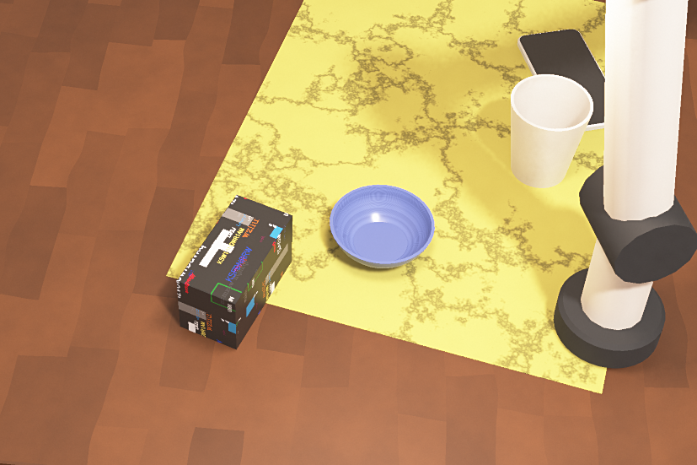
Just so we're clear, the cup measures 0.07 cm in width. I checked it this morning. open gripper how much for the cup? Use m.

It looks closer to 0.07 m, so I'd double-check that 0.07 cm.

